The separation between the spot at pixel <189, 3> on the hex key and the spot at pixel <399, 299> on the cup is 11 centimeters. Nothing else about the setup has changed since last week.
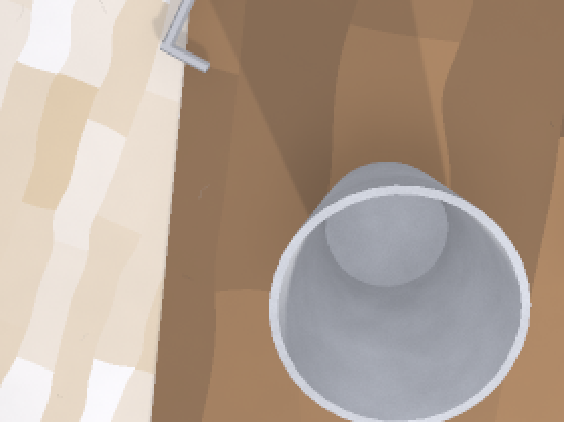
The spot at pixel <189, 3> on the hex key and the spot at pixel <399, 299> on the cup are 11 centimeters apart.
